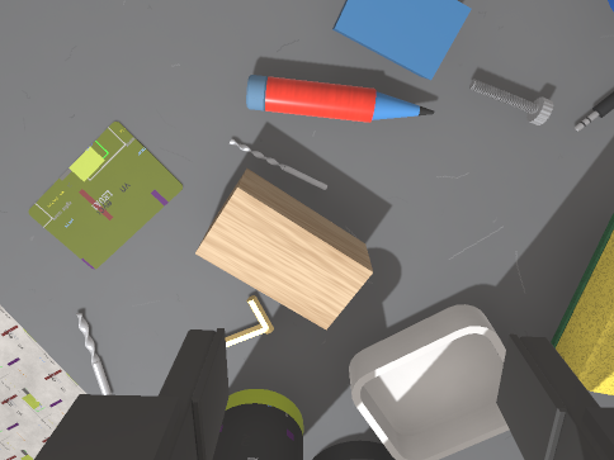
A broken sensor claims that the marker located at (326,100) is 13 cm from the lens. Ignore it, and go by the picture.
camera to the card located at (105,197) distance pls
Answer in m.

Around 0.29 m.

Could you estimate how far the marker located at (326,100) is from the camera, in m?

Around 0.252 m.

